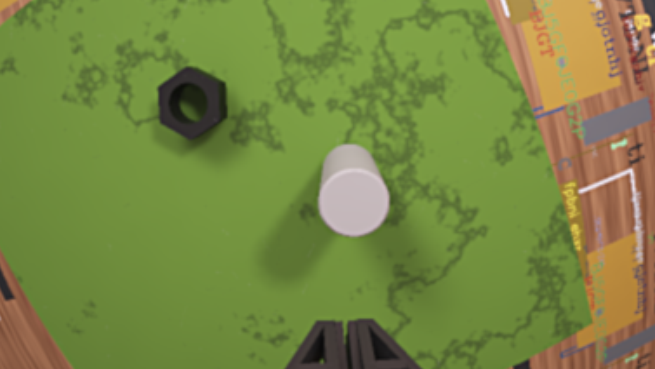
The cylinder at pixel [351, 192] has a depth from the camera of 209 millimetres.
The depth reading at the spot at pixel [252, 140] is 281 millimetres.
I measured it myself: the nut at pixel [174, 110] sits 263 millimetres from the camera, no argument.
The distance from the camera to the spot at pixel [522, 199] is 286 millimetres.
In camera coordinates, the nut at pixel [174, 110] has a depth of 263 millimetres.
